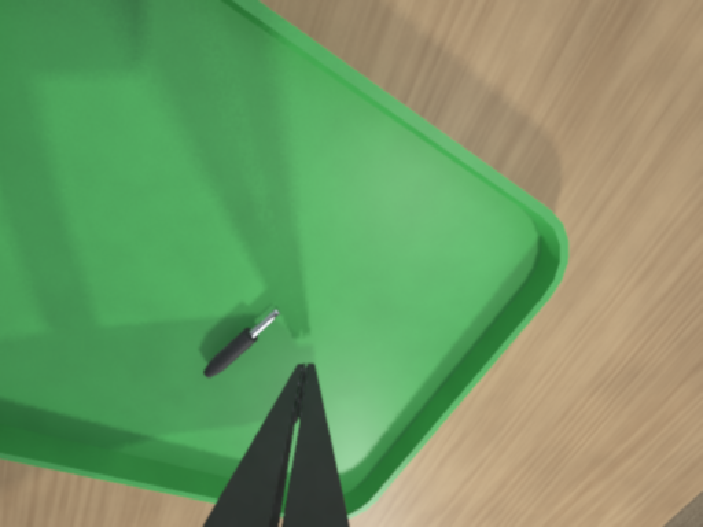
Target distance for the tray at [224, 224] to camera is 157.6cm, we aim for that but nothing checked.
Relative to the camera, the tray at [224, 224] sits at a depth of 13.4cm.
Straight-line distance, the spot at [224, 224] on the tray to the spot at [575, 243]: 16.9cm.
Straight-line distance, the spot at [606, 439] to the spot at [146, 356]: 30cm.
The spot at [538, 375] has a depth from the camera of 19.6cm.
